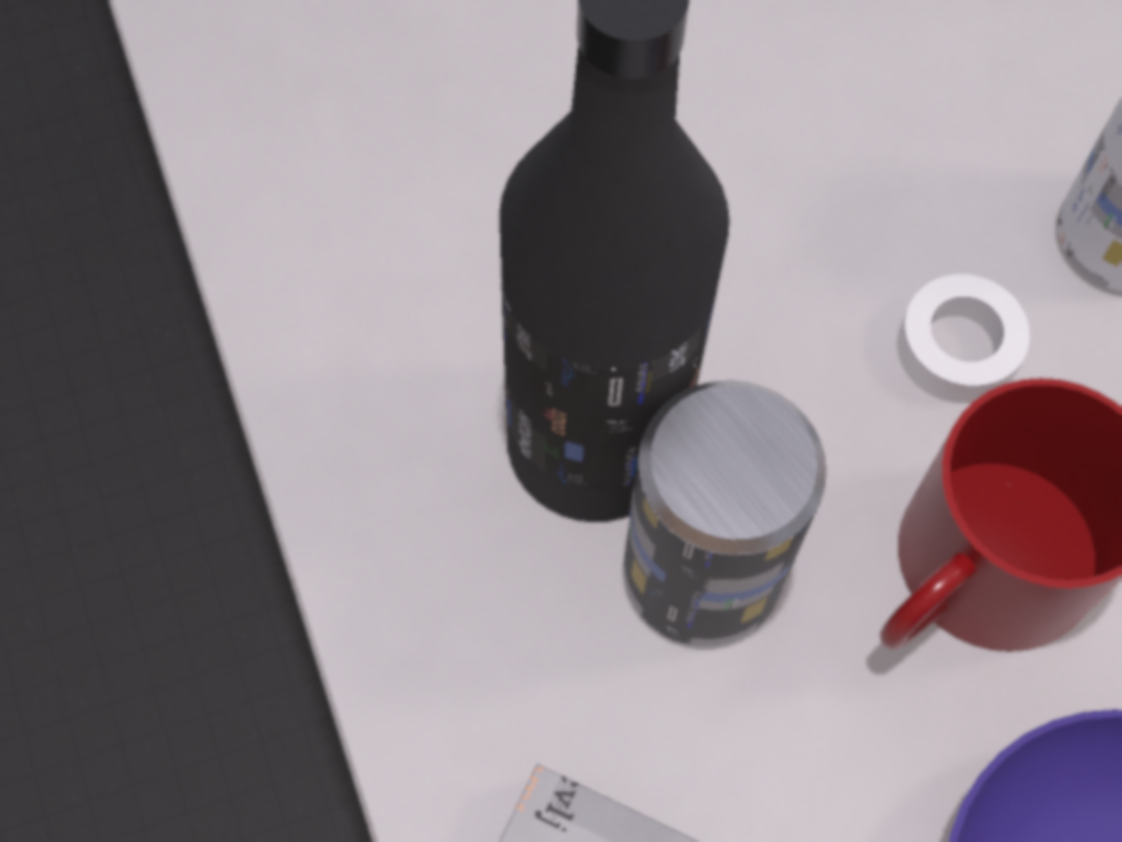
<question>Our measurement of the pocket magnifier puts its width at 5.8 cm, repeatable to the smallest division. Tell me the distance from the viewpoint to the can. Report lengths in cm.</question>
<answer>57.9cm</answer>
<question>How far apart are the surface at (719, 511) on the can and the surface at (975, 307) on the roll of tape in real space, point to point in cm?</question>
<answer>21.9cm</answer>
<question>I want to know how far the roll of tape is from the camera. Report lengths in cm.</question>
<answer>73.8cm</answer>
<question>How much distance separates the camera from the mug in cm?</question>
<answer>70.7cm</answer>
